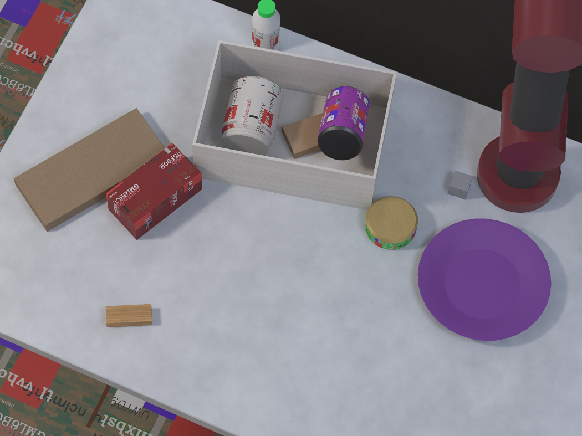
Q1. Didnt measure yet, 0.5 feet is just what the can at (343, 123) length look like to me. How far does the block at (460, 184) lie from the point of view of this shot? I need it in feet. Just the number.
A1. 9.7

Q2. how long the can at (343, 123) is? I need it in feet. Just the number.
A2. 0.4

